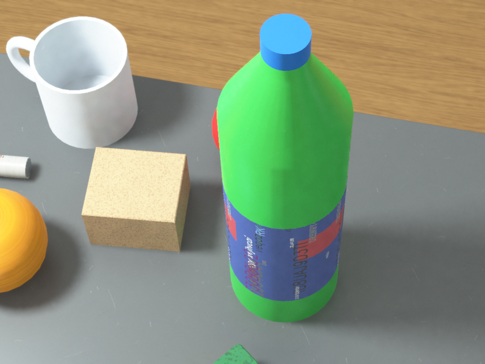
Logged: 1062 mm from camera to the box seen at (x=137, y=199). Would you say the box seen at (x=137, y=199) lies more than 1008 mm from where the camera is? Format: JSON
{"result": true}
